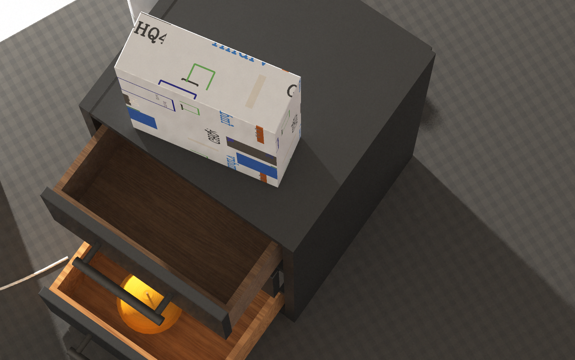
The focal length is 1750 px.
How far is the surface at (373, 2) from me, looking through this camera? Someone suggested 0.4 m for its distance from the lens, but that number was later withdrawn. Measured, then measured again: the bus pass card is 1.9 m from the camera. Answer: 2.33 m
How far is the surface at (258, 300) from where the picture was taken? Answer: 2.21 m
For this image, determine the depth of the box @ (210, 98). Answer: 1.66 m
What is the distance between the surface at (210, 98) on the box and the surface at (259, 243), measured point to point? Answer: 0.34 m
